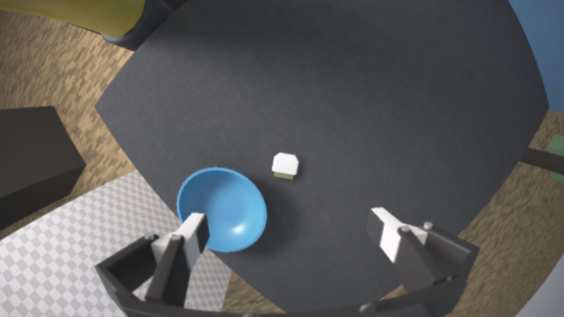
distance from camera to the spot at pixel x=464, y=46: 23 centimetres
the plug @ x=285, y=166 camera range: 26 centimetres
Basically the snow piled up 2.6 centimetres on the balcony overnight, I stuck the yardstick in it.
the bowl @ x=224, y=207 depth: 27 centimetres
